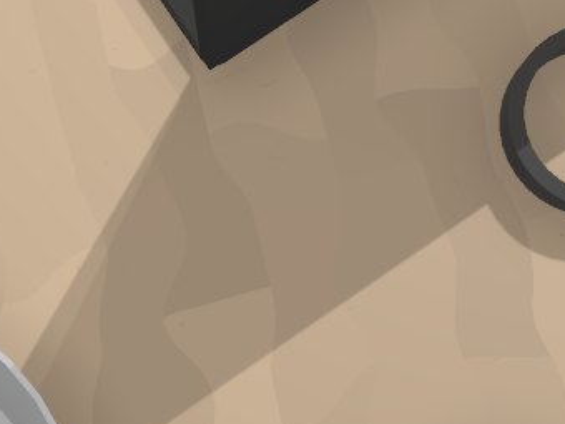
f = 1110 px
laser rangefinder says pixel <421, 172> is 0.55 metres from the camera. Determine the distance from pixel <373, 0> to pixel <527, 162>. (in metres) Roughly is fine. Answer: I get 0.12 metres.
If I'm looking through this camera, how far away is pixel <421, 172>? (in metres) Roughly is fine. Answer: That's 0.55 metres.
